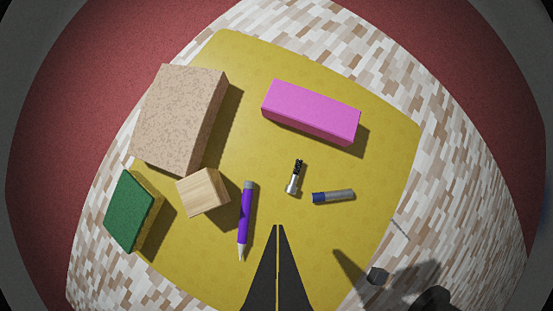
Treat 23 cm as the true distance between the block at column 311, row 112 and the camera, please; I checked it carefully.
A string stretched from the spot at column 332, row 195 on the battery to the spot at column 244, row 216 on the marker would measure 11.6 cm.
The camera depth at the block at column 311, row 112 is 23 cm.
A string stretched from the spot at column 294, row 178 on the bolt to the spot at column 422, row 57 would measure 209.7 cm.
